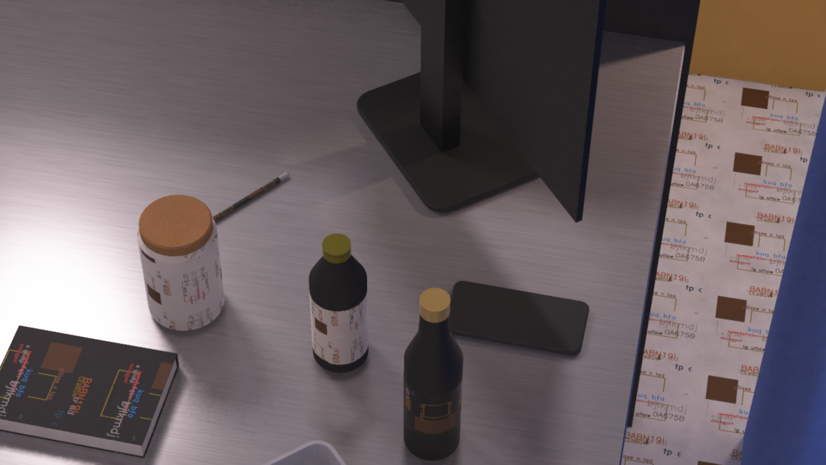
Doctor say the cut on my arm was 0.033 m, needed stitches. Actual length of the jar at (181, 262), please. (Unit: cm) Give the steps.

Distance from the camera ≈ 203.7 cm
Edges: (172, 195), (187, 330)
Apparent size = √((187 − 172)² + (330 − 195)²) = 136 px
Focal length ≈ 1860 px
Physical size = distance from the camera × apparent size ÷ focal length = 203.7 × 136 ÷ 1860 = 14.9 cm
